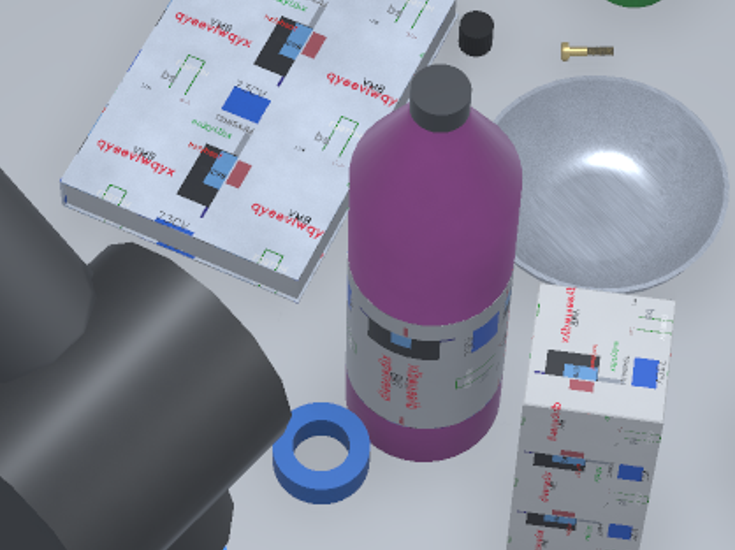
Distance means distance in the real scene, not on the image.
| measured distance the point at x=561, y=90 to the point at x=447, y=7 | 9 centimetres |
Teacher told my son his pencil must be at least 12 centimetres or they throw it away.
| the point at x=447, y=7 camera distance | 196 centimetres |
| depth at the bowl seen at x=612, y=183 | 193 centimetres |
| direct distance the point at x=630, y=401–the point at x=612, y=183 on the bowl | 32 centimetres |
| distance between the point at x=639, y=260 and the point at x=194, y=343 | 60 centimetres |
